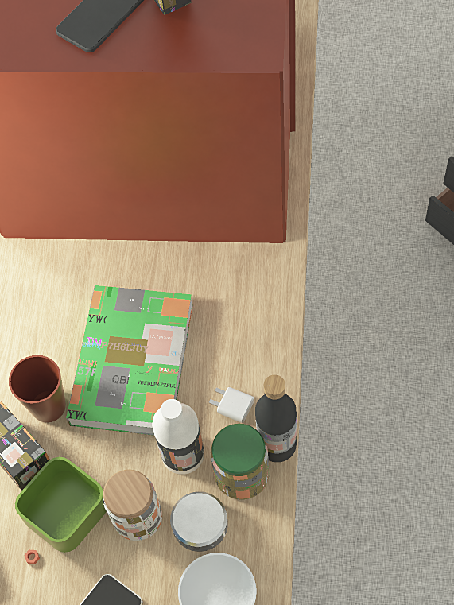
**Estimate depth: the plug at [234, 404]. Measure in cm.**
179 cm

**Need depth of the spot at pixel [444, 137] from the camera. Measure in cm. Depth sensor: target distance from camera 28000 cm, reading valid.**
Roughly 299 cm. The 28000 cm figure must have the wrong number or unit.

